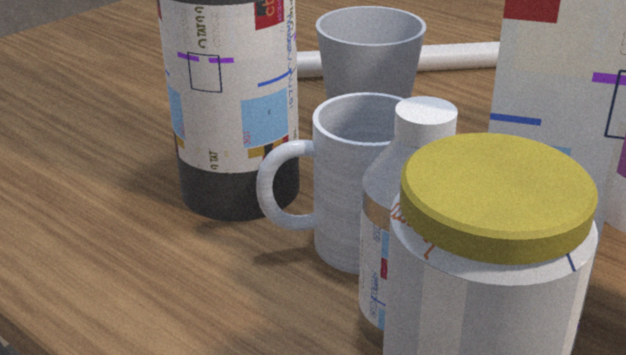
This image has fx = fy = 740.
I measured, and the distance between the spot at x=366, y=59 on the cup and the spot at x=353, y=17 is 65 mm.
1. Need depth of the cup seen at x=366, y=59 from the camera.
approximately 451 mm
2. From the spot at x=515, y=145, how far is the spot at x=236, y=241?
approximately 200 mm
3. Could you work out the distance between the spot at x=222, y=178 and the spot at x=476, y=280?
approximately 220 mm
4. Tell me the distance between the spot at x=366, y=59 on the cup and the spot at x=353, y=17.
65 mm
